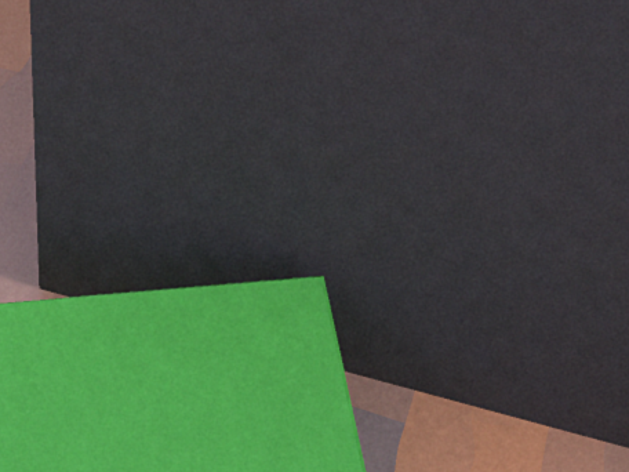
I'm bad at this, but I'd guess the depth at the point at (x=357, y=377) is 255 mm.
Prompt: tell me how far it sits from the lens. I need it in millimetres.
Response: 345 millimetres.

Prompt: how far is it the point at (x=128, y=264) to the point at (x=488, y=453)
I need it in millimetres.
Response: 79 millimetres.

